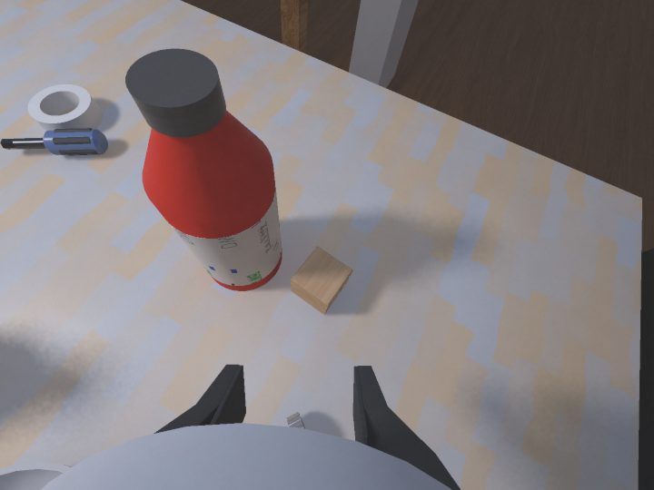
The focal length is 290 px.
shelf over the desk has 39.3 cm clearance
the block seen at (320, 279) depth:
20.8 cm
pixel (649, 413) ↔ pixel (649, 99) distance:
236.8 cm
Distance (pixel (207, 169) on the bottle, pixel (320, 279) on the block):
11.4 cm
